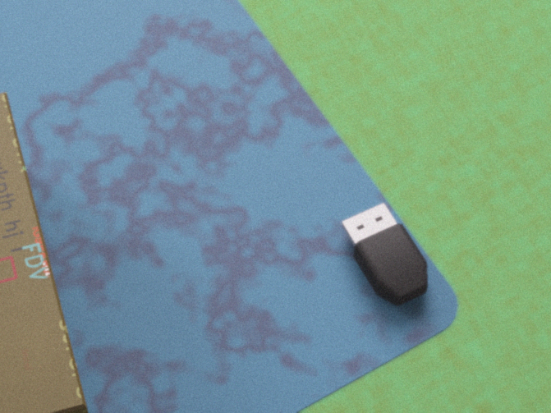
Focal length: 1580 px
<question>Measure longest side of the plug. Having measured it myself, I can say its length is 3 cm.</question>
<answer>3 cm</answer>
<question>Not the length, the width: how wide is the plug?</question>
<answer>1.7 cm</answer>
